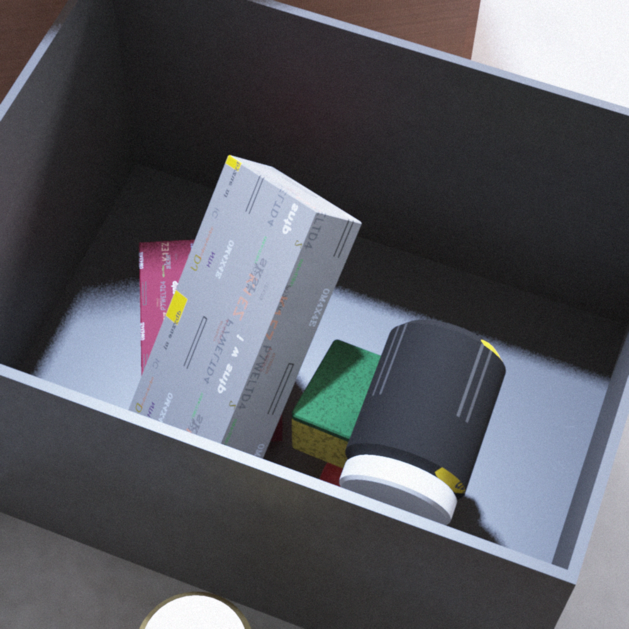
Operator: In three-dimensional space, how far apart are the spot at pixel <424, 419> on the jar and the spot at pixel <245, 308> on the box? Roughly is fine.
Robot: Roughly 13 centimeters.
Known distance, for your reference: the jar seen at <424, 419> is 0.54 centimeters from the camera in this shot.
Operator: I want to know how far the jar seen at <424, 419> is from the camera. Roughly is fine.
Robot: About 79 centimeters, going by the photo. Is 0.54 centimeters a typo?
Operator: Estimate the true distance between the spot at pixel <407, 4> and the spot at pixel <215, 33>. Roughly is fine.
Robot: Roughly 16 centimeters.
